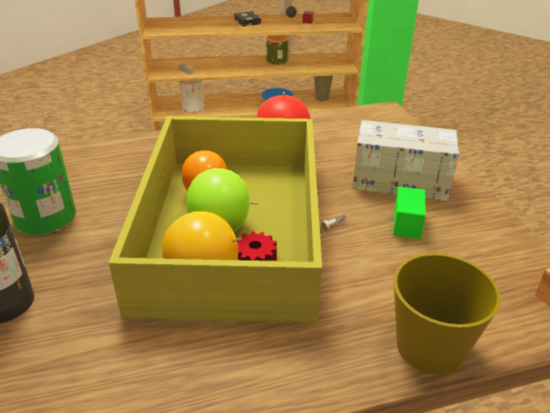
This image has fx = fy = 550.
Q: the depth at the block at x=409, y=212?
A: approximately 64.6 cm
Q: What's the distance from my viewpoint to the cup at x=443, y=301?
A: approximately 53.9 cm
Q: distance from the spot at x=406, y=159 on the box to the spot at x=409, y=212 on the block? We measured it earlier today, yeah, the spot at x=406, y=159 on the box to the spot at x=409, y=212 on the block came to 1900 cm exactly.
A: About 9.1 cm, going by the photo. Is 1900 cm a typo?
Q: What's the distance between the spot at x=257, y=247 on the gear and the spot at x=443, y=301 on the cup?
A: approximately 21.2 cm
